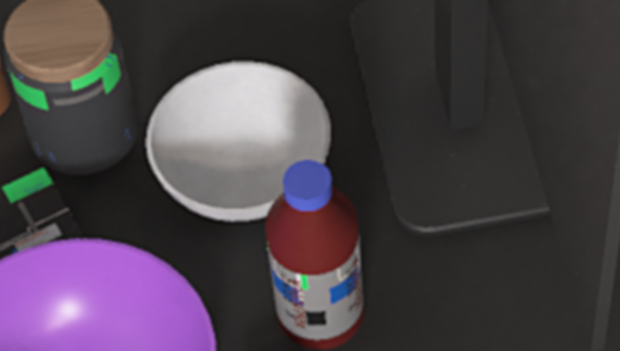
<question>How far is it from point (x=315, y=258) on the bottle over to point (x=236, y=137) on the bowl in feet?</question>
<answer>0.7</answer>
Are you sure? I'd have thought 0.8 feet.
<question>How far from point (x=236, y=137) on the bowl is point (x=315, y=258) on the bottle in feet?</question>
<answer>0.7</answer>
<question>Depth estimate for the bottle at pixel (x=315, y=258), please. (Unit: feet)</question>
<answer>4</answer>
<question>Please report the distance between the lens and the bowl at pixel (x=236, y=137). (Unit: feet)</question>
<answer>4.6</answer>
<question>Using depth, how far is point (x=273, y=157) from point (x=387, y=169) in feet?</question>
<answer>0.3</answer>
